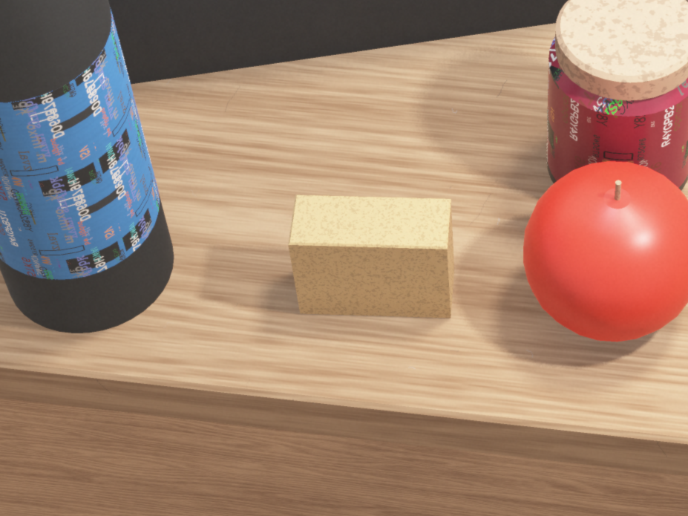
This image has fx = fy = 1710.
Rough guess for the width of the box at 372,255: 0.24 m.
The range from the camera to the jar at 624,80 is 0.72 m.
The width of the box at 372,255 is 0.07 m.
